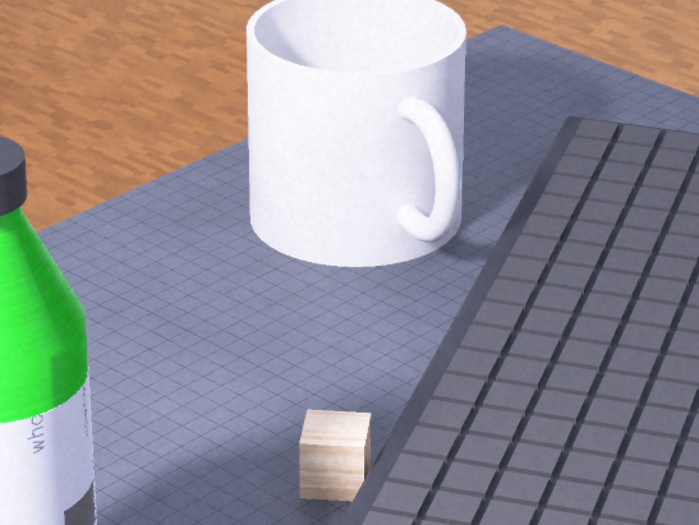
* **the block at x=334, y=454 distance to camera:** 948 mm
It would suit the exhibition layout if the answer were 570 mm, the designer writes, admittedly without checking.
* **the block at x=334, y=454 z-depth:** 948 mm
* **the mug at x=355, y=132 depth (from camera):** 1078 mm
